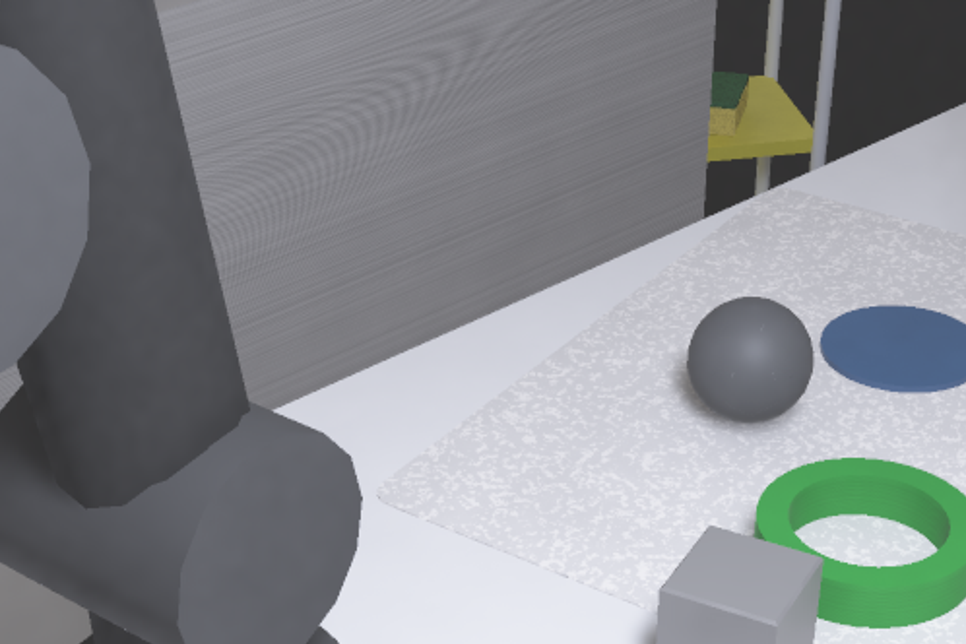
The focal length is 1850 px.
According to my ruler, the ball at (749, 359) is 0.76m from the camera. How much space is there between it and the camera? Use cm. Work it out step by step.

Distance: about 76.0 cm (your figure)
Answer: 76.0 cm
